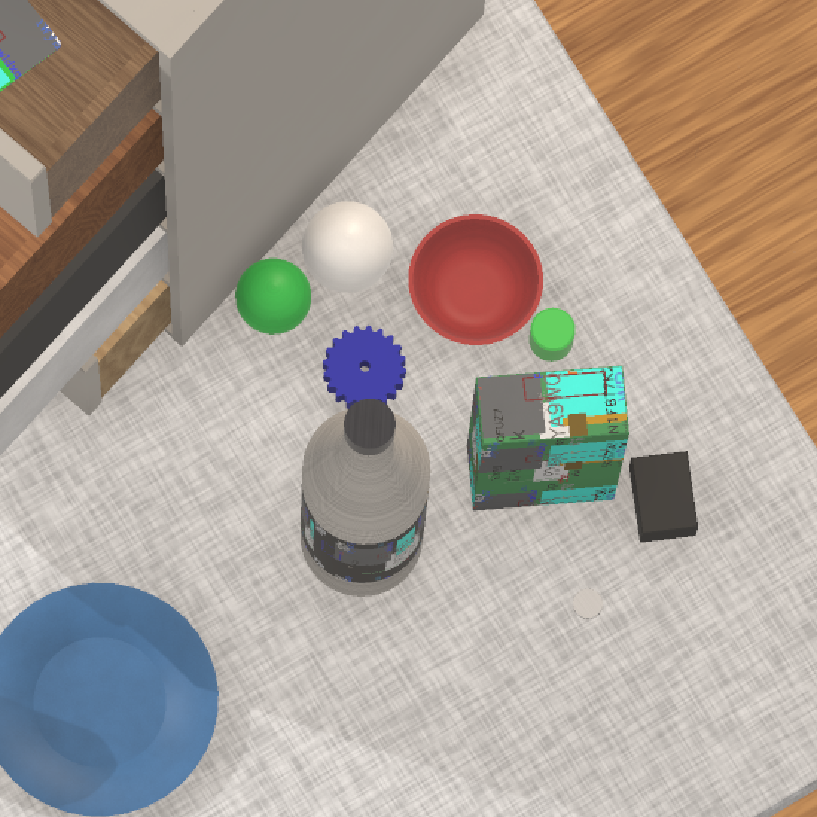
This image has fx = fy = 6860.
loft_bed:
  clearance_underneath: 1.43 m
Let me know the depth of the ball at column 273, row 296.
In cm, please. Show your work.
Physical size ≈ 4.6 cm
Edge pixels: (235, 296), (310, 296)
Size in the image = 310 − 235 = 75 px
Distance = focal length × physical size / size in the image = 6860 × 4.6 / 75 = 420.7 cm
